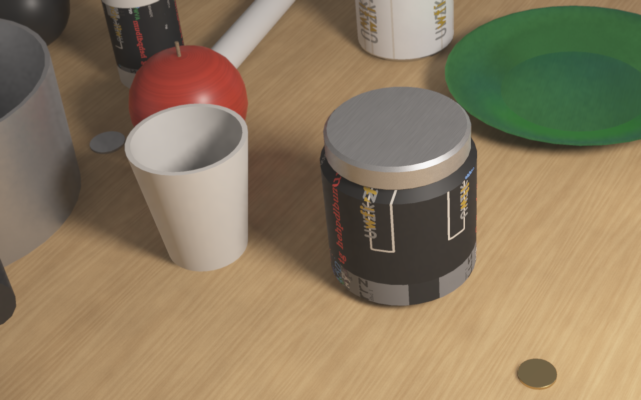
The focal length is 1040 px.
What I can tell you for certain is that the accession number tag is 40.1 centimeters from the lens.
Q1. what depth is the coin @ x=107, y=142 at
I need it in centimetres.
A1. approx. 73.3 centimeters

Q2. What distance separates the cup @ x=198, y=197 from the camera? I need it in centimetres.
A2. approx. 57.7 centimeters

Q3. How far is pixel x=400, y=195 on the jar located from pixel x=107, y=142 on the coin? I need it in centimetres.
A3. approx. 28.1 centimeters

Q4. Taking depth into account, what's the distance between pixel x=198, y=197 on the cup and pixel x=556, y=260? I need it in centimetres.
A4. approx. 20.9 centimeters

